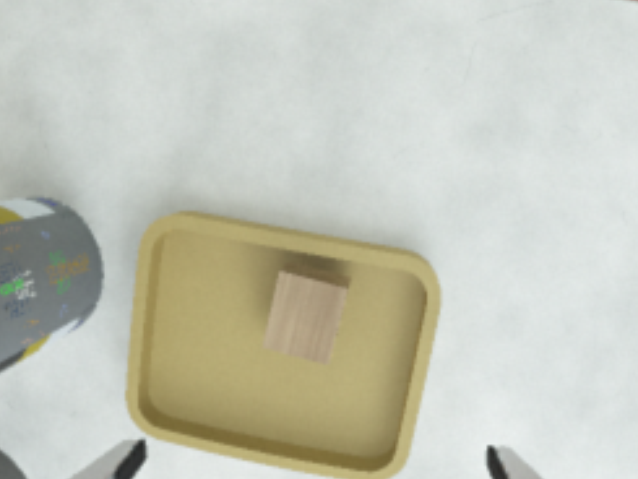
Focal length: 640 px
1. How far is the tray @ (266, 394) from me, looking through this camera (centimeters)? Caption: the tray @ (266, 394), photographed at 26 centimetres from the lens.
26 cm
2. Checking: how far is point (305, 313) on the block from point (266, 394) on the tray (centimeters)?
4.9 cm
